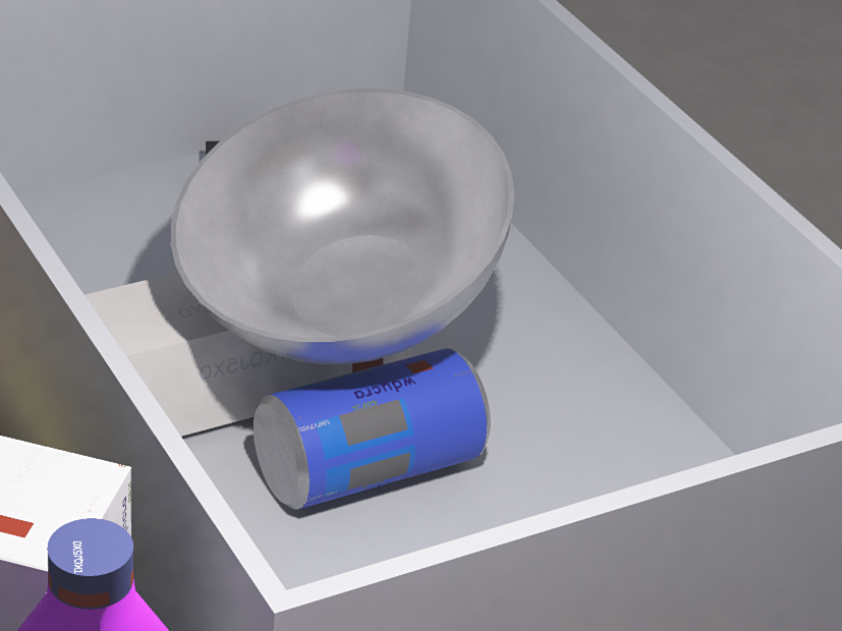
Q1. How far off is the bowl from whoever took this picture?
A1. 132 cm

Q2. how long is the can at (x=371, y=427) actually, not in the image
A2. 13 cm

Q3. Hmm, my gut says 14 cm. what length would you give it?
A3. 13 cm

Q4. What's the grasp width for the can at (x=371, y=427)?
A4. 6 cm

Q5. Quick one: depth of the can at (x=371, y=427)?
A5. 124 cm

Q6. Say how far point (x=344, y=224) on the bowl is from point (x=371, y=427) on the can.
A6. 15 cm

